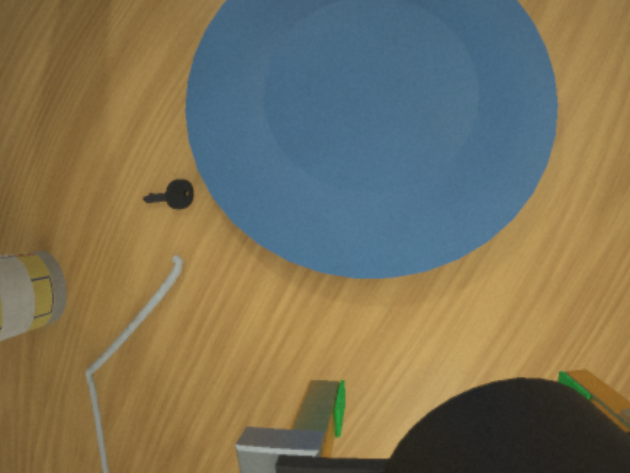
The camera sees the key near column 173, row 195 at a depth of 24.9 centimeters.
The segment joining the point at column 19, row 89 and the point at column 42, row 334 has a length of 22.2 centimeters.
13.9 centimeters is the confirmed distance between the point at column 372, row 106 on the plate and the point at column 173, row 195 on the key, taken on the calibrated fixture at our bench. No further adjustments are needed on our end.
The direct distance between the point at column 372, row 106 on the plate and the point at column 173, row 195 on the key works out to 13.9 centimeters.
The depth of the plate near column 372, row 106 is 22.7 centimeters.
